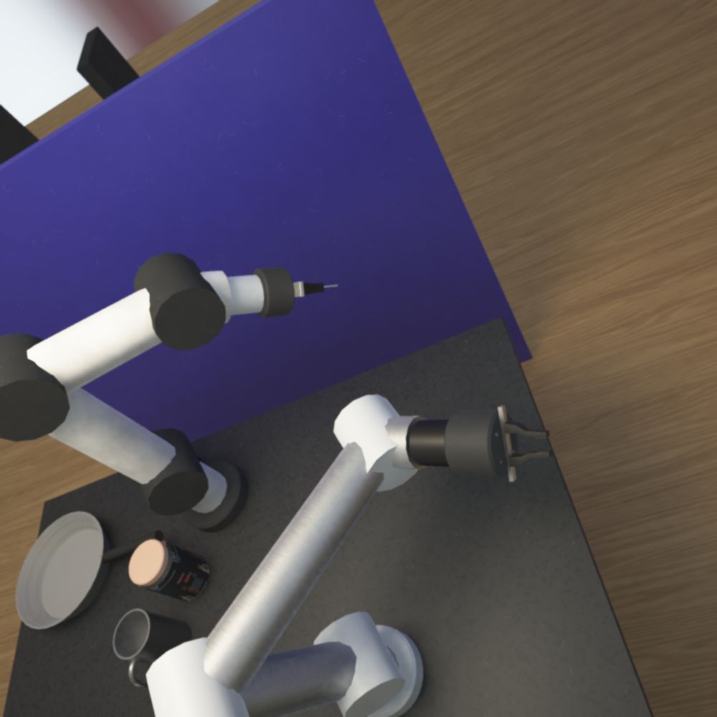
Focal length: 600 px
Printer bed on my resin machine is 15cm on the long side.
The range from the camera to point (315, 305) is 150cm.
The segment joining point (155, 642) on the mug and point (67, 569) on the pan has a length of 42cm.
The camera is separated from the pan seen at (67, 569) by 132cm.
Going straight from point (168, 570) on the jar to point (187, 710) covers 44cm.
